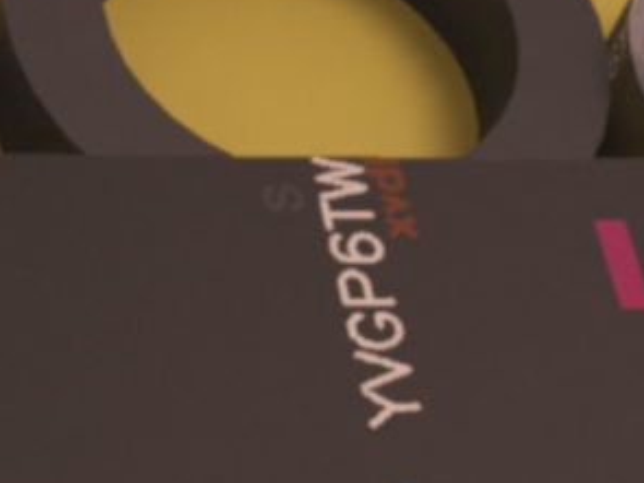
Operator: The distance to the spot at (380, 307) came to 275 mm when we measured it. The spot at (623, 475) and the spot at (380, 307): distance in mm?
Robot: 39 mm
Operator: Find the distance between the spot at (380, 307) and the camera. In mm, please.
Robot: It's 275 mm away.
